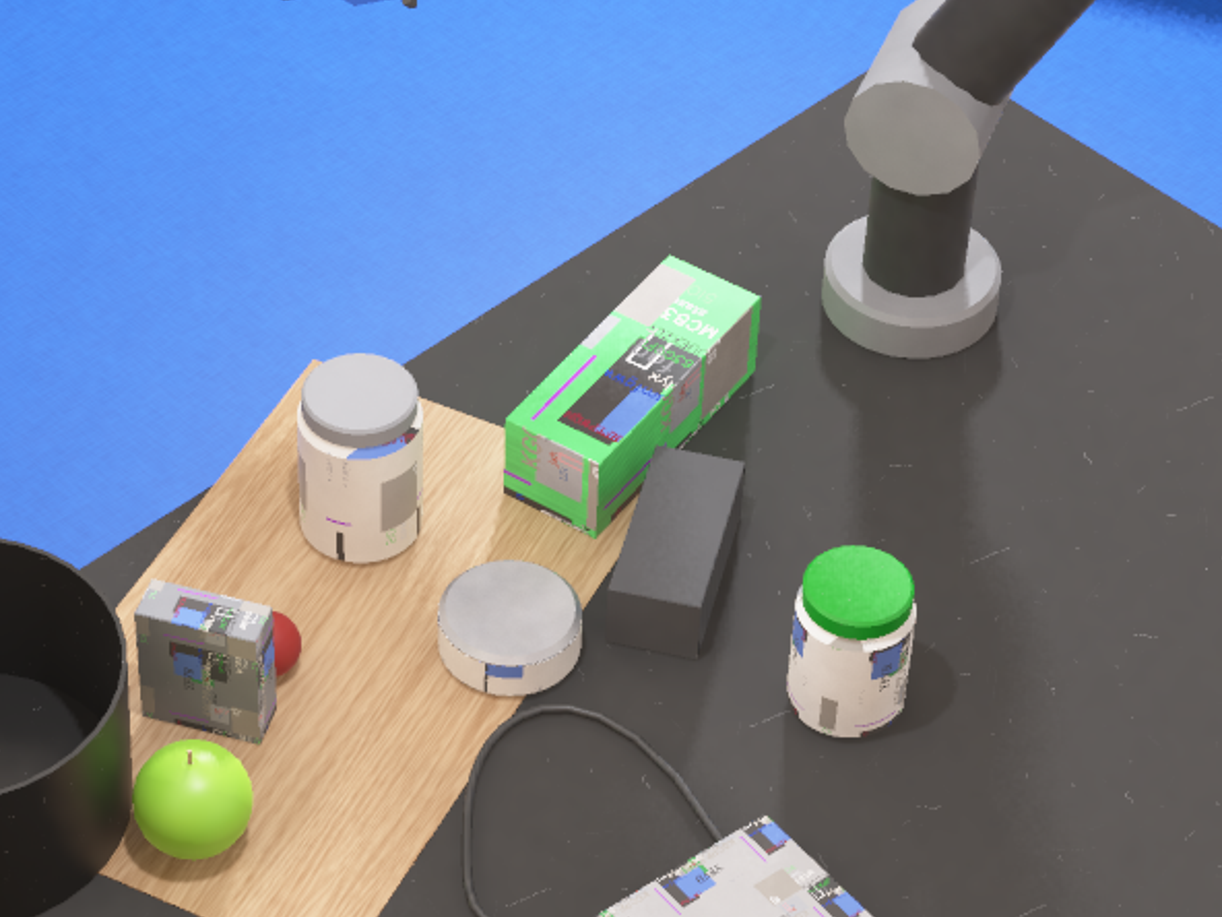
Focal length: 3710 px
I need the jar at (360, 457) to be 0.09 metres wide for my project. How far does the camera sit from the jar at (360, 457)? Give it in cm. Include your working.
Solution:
True size ≈ 7.4 cm
Endpoints: (298, 457), (422, 457)
Size in pixels = 422 - 298 = 124 px
Distance = focal length * true size / size in pixels = 3710 * 7.4 / 124 = 221.4 cm
